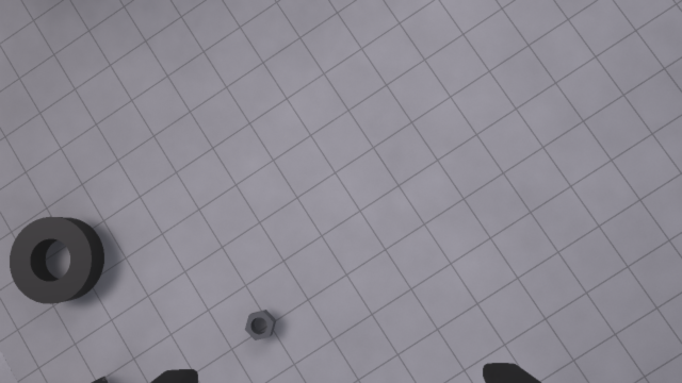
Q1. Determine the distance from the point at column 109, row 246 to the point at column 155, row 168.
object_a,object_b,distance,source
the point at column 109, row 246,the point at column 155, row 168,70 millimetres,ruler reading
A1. 70 millimetres

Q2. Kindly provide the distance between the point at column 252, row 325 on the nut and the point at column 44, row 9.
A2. approx. 306 millimetres

